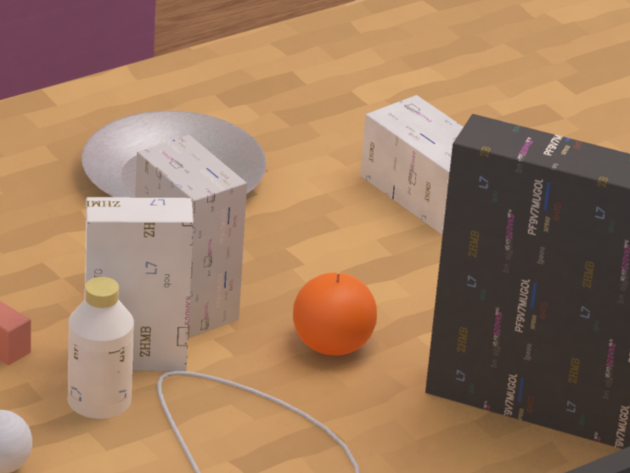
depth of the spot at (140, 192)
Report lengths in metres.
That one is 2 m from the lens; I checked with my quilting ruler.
2 m.

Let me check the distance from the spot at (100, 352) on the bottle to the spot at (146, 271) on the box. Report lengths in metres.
Roughly 0.07 m.

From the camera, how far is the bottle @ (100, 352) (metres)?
Roughly 1.89 m.

